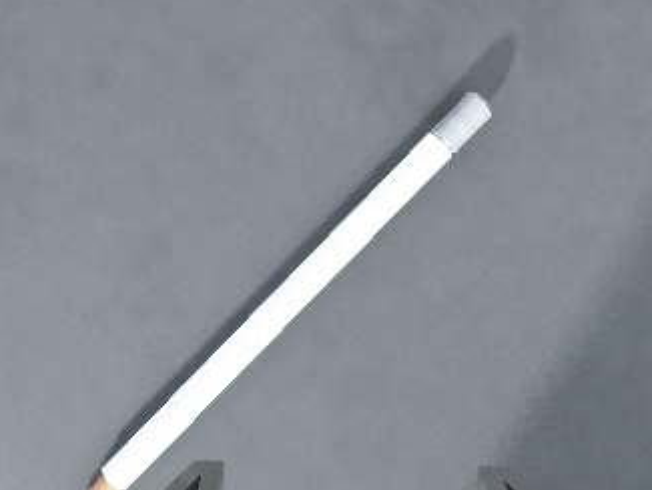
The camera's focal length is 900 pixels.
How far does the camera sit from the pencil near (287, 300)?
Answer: 20.7 cm
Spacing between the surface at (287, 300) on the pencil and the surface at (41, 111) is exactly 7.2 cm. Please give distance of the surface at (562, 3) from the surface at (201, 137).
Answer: 9.3 cm
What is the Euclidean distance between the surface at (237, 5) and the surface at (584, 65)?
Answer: 8.7 cm
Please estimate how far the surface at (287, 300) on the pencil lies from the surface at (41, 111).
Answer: 7.2 cm
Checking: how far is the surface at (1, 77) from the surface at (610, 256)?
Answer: 15.6 cm
